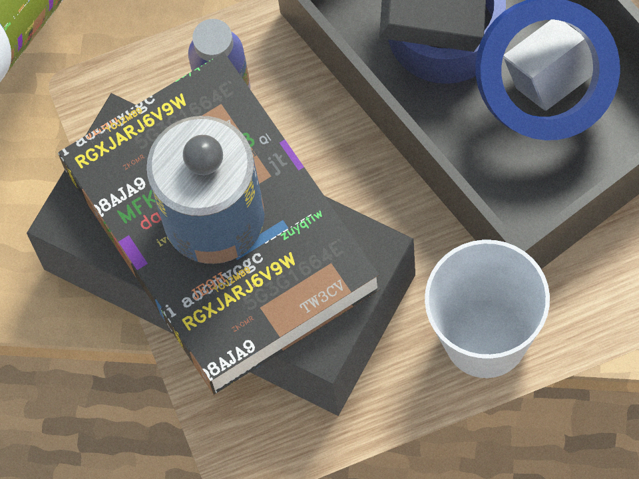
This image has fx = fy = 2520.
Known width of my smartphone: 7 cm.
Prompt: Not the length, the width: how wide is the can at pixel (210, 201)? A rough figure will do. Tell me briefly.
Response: Something like 7 cm.

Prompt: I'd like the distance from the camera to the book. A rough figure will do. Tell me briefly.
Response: Looks like 182 cm.

